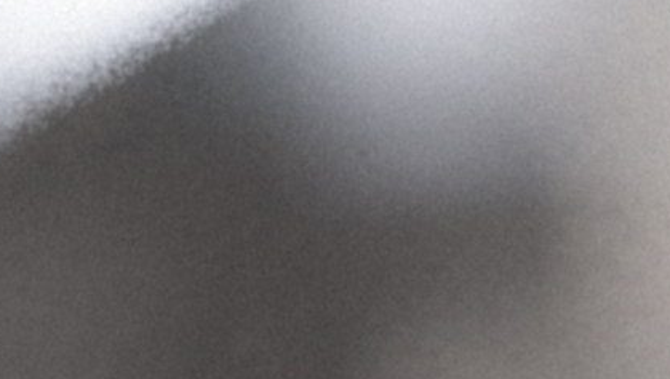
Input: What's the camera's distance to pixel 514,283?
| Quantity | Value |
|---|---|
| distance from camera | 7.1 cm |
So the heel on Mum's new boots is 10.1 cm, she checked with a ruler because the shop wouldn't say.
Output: Measured from the camera, pixel 514,283 is 7.1 cm away.
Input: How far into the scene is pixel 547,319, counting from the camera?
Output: Pixel 547,319 sits 7.2 cm from the camera.
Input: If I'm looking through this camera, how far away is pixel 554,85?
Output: The depth of pixel 554,85 is 6.4 cm.
